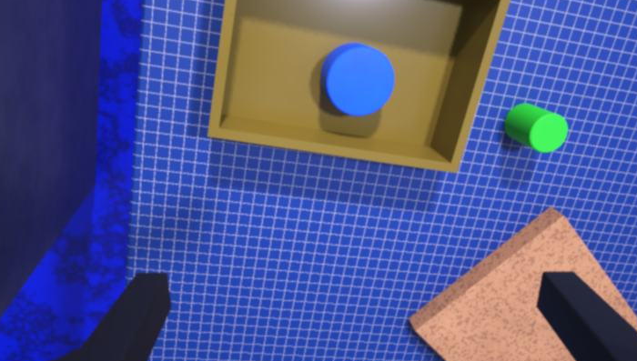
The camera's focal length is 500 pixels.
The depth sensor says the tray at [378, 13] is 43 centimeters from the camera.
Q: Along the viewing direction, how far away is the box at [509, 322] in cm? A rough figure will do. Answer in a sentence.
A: The range from the camera to the box at [509, 322] is 55 centimeters.
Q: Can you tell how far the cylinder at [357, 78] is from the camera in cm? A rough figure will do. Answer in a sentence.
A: The depth of the cylinder at [357, 78] is 41 centimeters.
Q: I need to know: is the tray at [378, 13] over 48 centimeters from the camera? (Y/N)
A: N.
